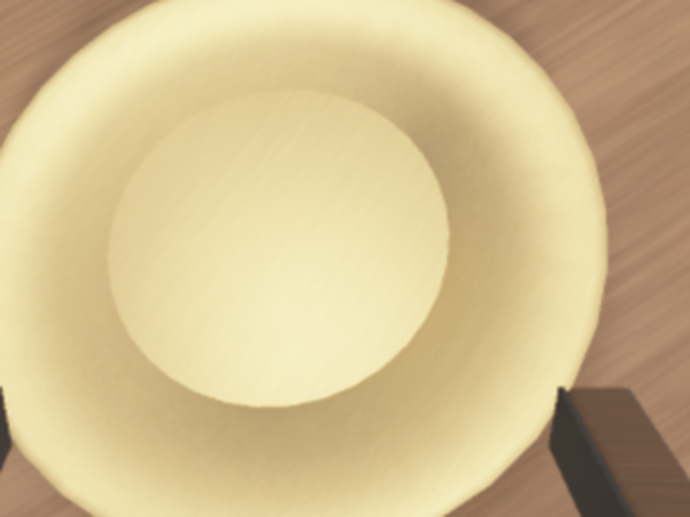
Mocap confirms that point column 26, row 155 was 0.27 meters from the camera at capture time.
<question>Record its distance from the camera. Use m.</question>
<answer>0.27 meters</answer>
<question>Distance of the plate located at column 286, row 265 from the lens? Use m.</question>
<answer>around 0.261 meters</answer>
